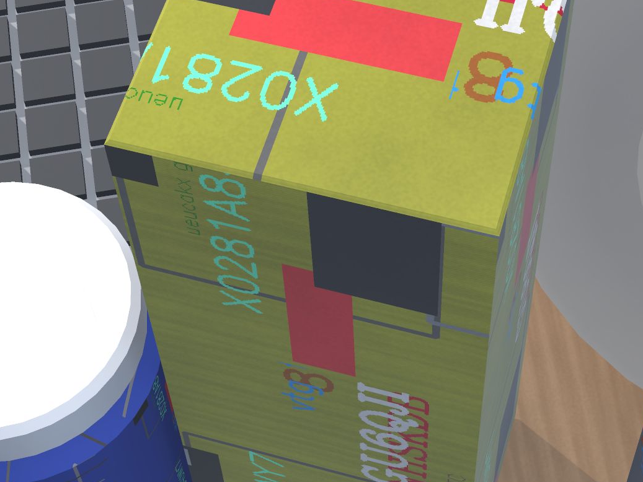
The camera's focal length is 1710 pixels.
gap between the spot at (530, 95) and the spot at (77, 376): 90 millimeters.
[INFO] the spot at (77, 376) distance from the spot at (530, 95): 90 millimeters
